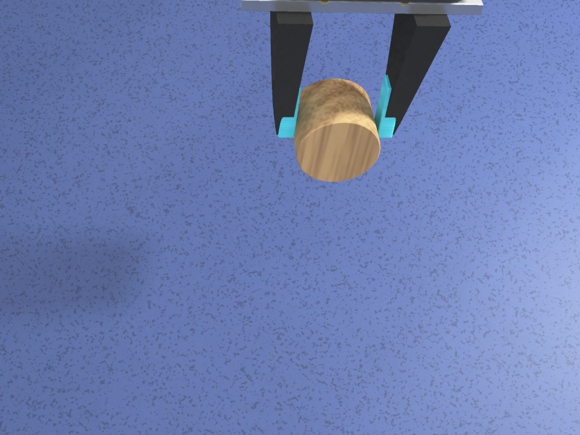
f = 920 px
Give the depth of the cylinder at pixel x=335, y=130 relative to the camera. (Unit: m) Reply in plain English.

Close to 0.43 meters.

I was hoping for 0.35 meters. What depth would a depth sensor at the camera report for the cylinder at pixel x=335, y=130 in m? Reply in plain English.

Roughly 0.43 meters.

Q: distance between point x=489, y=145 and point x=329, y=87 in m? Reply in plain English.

Looks like 0.173 meters.

